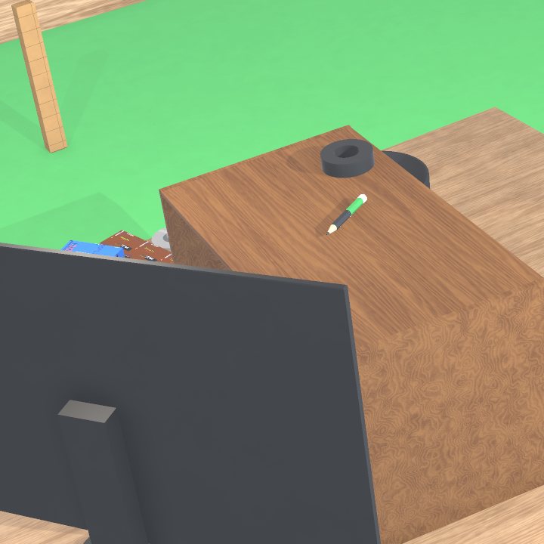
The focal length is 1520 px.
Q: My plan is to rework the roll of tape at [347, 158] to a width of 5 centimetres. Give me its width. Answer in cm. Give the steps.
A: Depth ~ 186.3 cm
Edges: (321, 161), (373, 155)
Apparent size = sqrt((373 - 321)**2 + (161 - 155)**2) = 52 px
Physical size = depth * apparent size / focal length = 186.3 * 52 / 1520 = 6.4 cm
